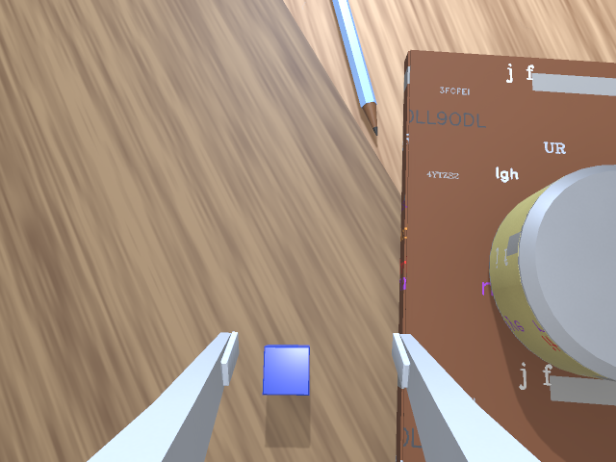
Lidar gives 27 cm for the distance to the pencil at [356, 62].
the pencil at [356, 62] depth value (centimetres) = 27
